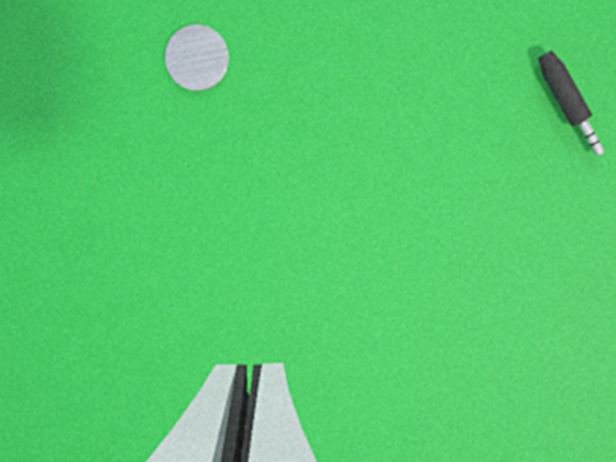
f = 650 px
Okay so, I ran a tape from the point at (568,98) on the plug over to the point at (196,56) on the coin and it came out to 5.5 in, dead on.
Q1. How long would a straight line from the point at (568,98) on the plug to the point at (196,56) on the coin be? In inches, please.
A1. 5.5

